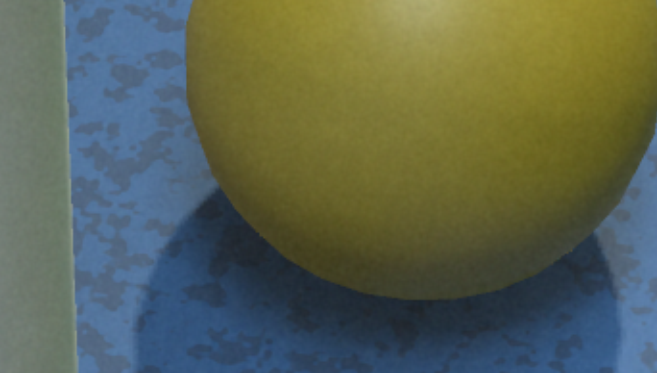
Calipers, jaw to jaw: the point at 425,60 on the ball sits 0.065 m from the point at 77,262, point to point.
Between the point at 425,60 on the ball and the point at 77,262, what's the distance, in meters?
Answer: 0.065 m
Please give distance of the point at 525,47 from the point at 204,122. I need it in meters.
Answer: 0.041 m
